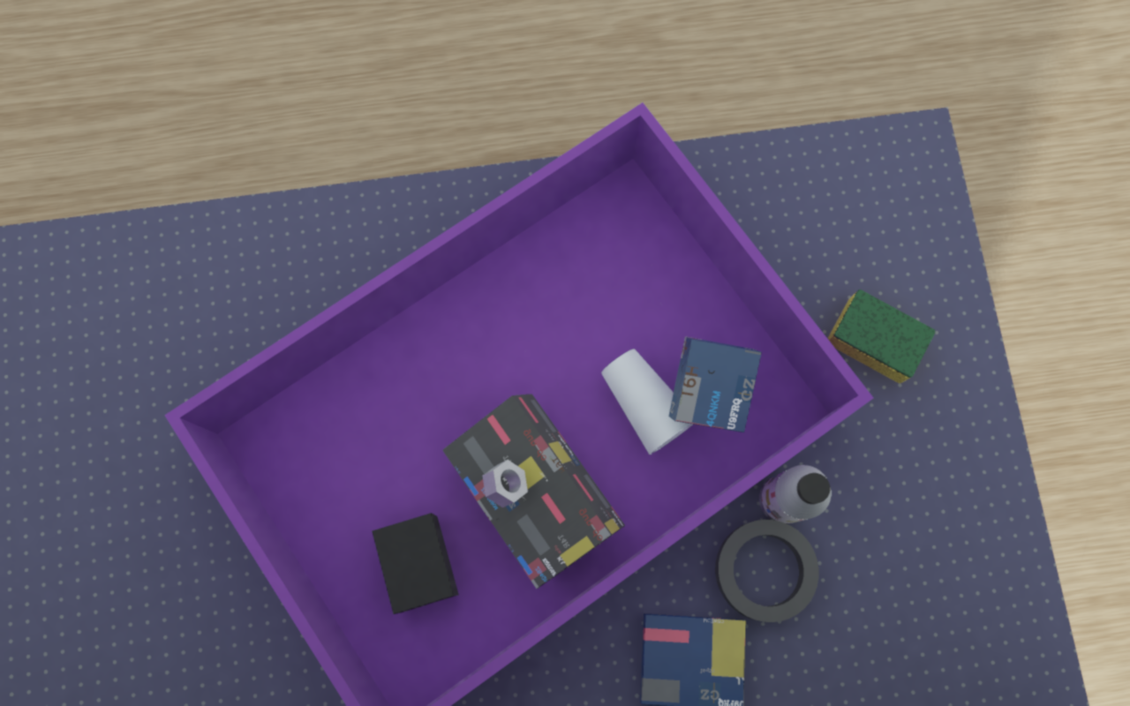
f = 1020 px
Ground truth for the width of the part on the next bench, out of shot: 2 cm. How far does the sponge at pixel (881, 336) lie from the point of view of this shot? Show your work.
Actual span ≈ 7.1 cm
Edge pixels: (865, 365), (896, 309)
Span in pixels = √((896 − 865)² + (365 − 309)²) = 64 px
Depth = focal length × actual span ÷ span in pixels = 1020 × 7.1 ÷ 64 = 113.2 cm
